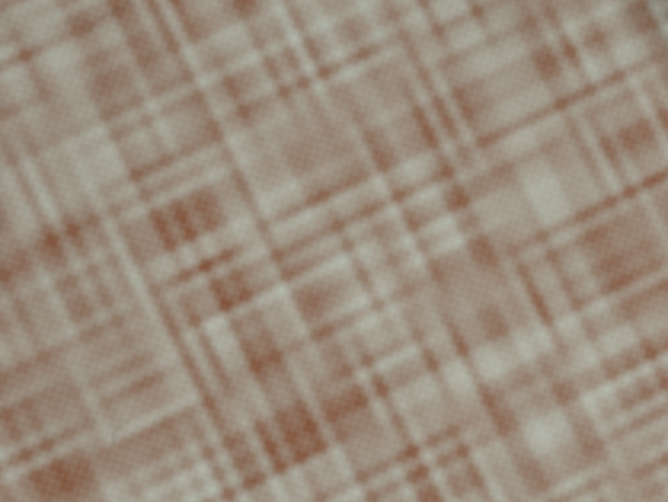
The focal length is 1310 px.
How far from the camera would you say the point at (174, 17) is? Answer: Close to 15.7 cm.
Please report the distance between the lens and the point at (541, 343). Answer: Somewhere near 15 cm.
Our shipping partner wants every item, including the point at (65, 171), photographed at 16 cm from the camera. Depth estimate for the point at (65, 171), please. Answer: The depth is 15.7 cm.
